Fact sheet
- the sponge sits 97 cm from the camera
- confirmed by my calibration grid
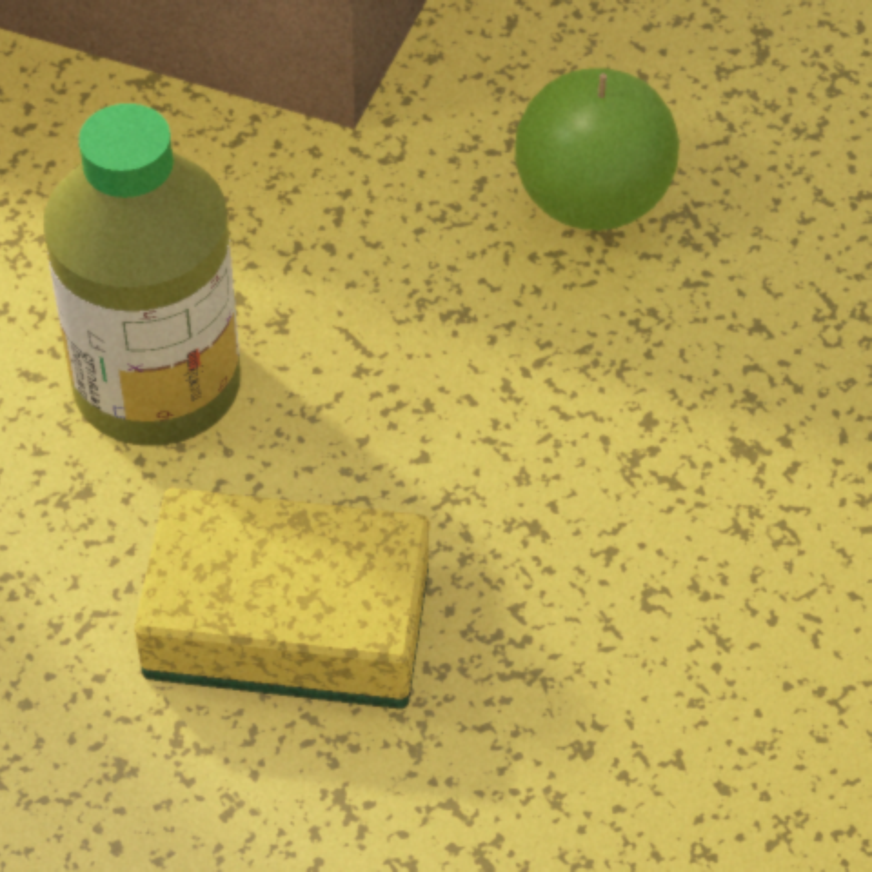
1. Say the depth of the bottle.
97.9 cm
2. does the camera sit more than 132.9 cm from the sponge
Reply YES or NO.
NO
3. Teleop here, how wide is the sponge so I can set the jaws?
7.7 cm
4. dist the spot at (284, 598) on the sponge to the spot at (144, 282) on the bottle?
13.7 cm
